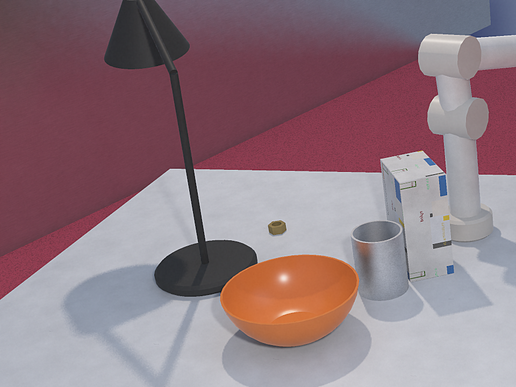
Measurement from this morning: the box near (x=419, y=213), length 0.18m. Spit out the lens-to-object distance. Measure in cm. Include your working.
True size ≈ 18.0 cm (from the question)
Edge pixels: (411, 153), (425, 278)
Apparent size = √((425 - 411)² + (278 - 153)²) = 126 px
Focal length ≈ 890 px
Depth = focal length · true size / apparent size = 890 · 18.0 / 126 = 127.1 cm
